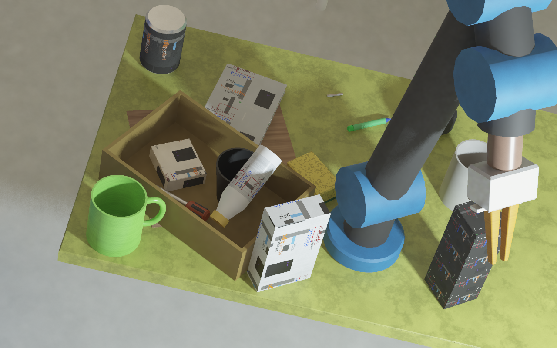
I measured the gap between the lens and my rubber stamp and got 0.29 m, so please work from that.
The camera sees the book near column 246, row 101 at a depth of 2.63 m.
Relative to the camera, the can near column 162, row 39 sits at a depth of 2.59 m.
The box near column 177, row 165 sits 2.49 m from the camera.
